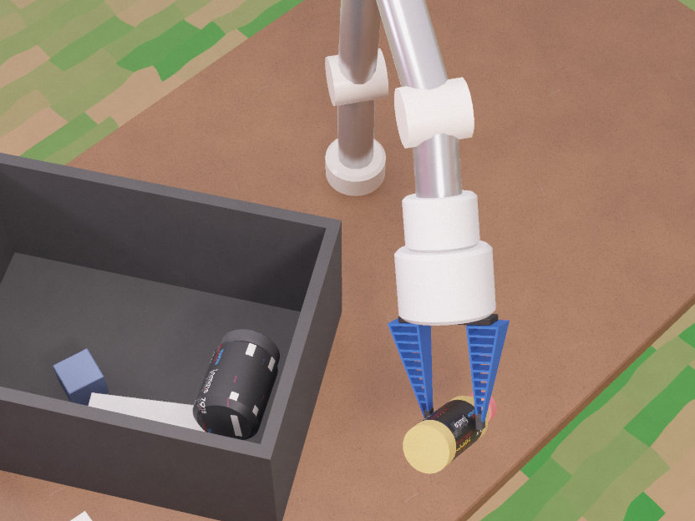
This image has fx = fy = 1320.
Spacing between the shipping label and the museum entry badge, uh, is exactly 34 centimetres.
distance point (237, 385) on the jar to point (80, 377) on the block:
19 centimetres
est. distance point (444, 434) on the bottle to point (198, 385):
35.1 centimetres
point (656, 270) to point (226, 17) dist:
150.1 centimetres
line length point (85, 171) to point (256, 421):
30.4 centimetres
